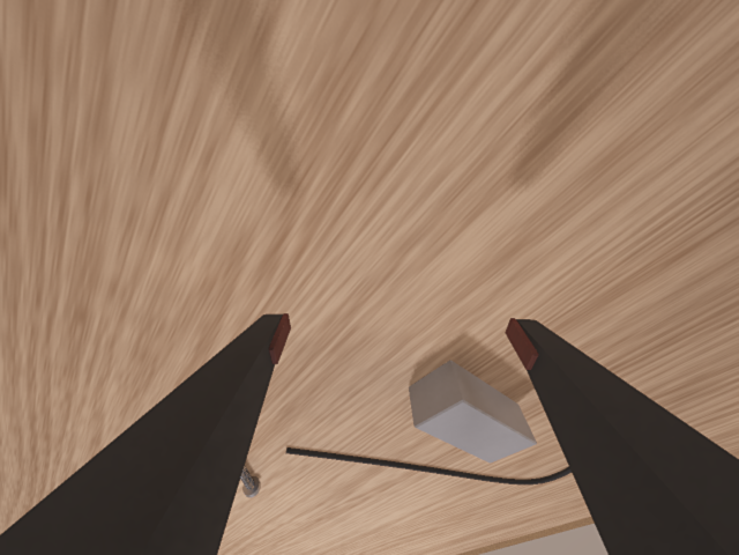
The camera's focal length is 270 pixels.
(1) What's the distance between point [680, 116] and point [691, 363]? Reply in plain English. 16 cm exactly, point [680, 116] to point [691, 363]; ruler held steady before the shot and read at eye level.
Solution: I get 16 cm.
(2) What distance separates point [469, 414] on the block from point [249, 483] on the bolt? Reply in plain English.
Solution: Straight line: 21.4 cm.
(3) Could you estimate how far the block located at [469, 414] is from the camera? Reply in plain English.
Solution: Depth: 14.9 cm.
